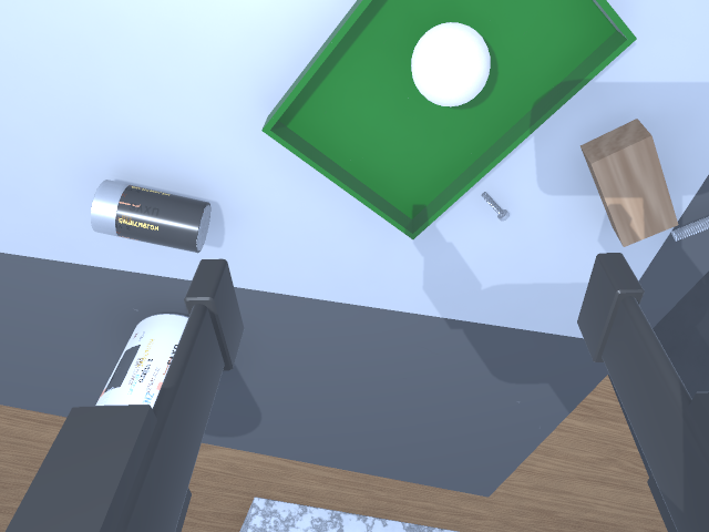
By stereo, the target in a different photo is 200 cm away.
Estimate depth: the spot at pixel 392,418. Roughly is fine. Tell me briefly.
Measured from the camera, the spot at pixel 392,418 is 50 cm away.

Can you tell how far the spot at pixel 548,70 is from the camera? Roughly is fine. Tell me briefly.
Along the camera's viewing axis, the spot at pixel 548,70 is 28 cm out.

